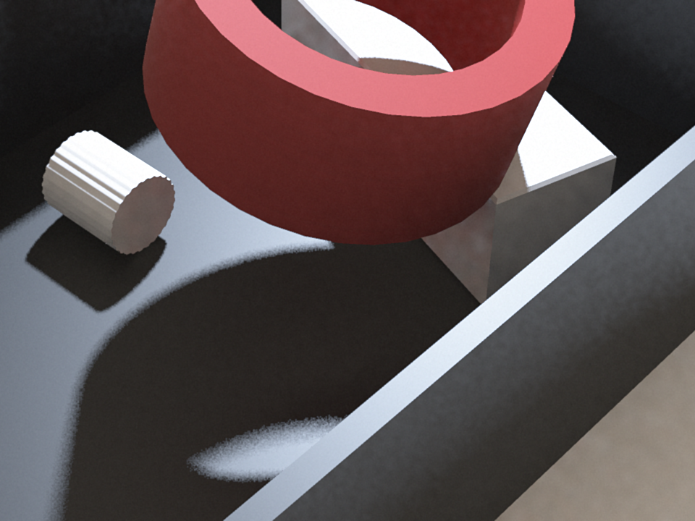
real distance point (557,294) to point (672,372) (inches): 3.5
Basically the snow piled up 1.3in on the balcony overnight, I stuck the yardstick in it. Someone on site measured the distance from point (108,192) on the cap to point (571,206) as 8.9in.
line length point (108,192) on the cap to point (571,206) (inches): 8.9
